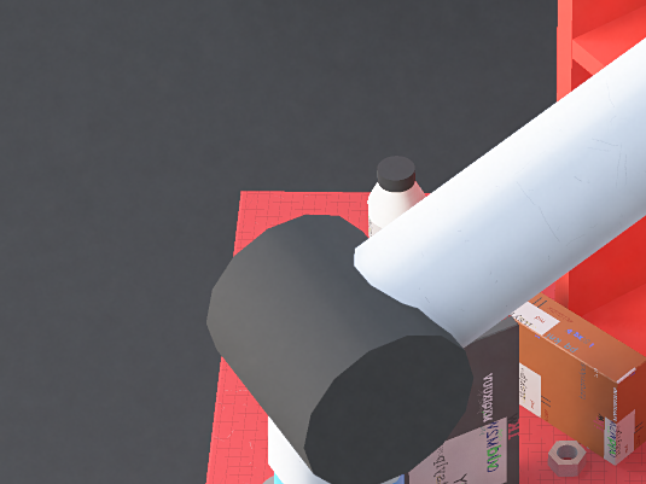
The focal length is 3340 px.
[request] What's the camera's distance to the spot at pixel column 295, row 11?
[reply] 4.28 m, roughly.
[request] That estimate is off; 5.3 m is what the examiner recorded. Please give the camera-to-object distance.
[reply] Depth: 5.3 m.
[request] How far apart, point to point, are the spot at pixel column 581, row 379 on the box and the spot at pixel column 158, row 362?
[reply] It comes to 1.65 m.
